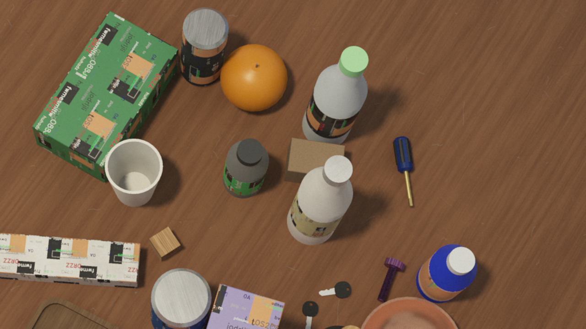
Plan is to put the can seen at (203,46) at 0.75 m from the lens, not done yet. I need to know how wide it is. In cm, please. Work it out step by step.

Distance from the camera ~ 148.5 cm
Endpoints: (181, 45), (225, 48)
Size in pixels = sqrt((225 - 181)**2 + (48 - 45)**2) = 44 px
Focal length ~ 1270 px
Physical size = distance from the camera * size in pixels / focal length = 148.5 * 44 / 1270 = 5.1 cm
